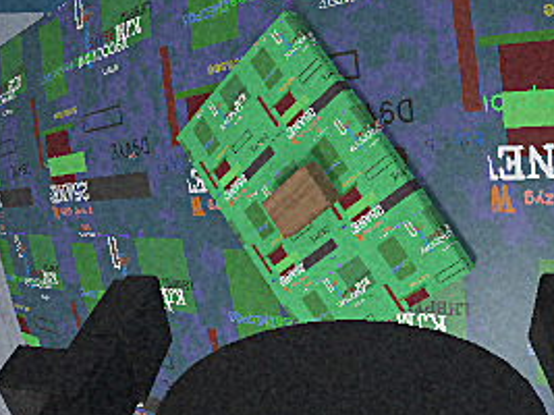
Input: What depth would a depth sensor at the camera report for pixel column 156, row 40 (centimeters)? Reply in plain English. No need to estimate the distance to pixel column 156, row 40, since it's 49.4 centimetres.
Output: No need to estimate: it's 49.4 centimetres.
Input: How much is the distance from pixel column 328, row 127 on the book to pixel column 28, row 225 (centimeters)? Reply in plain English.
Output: It comes to 56.7 centimetres.
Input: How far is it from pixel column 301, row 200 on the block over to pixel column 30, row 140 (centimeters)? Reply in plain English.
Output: 49 centimetres
